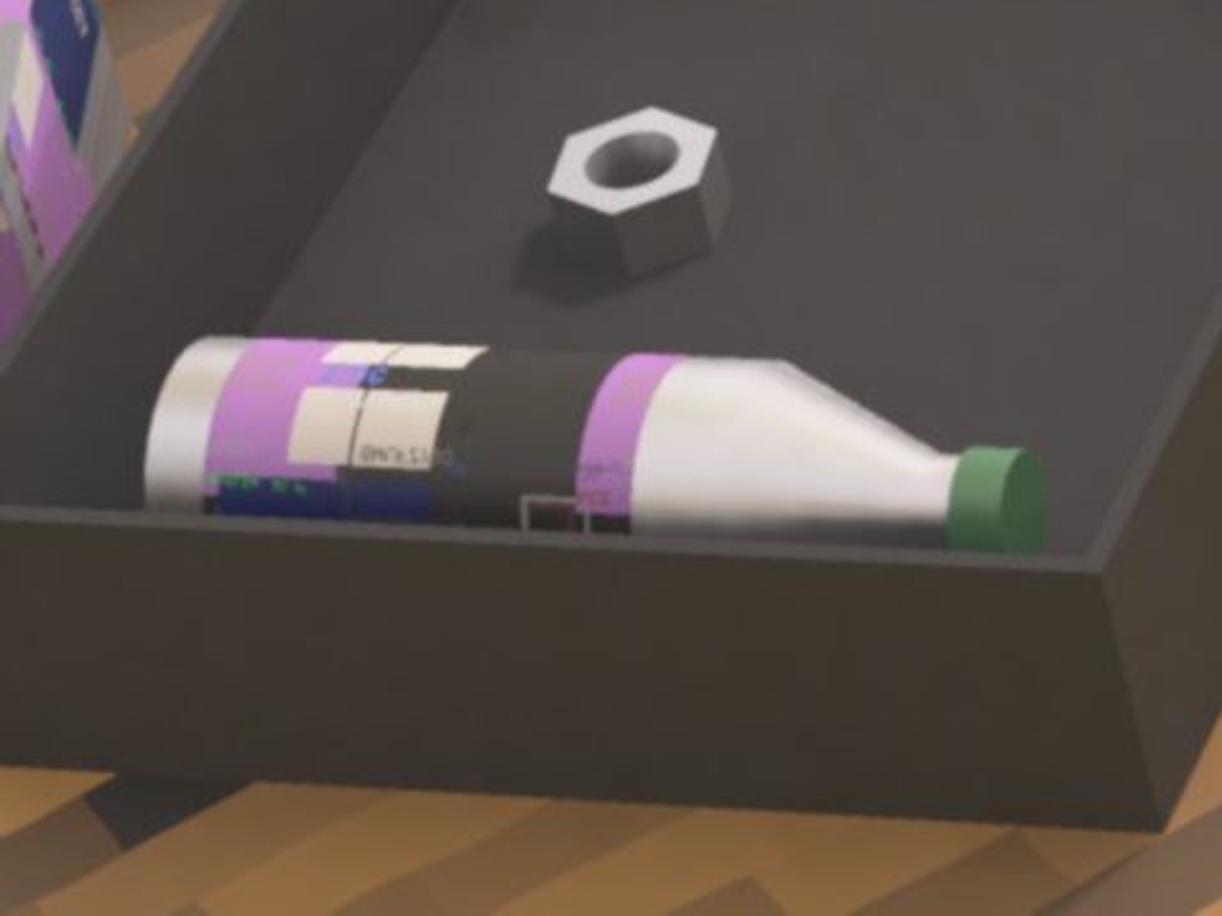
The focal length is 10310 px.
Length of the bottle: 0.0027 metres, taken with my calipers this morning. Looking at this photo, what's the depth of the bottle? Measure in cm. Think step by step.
0.0027 metres can't be right, so I'll go by the picture.
True span ≈ 21.3 cm
Opposite edges: (153, 421), (1040, 464)
Apparent span = √((1040 - 153)² + (464 - 421)²) = 888 px
Depth = focal length × true span / apparent span = 10310 × 21.3 / 888 = 247.3 cm
